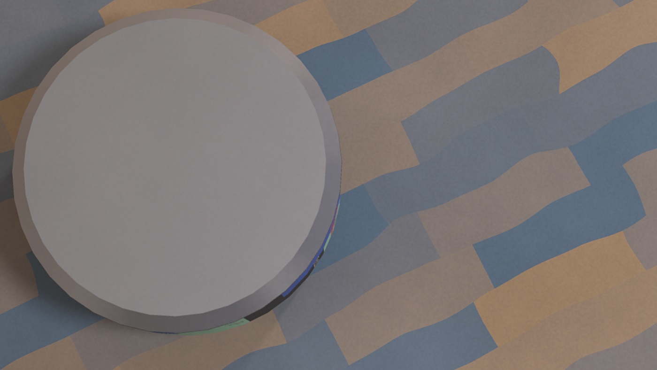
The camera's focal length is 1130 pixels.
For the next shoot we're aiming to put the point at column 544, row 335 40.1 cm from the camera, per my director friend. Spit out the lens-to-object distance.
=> Approx. 31.6 cm
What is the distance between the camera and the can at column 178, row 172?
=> Approx. 28.8 cm
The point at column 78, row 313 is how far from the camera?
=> Approx. 31.7 cm
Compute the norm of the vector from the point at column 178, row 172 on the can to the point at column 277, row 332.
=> Approx. 5.8 cm
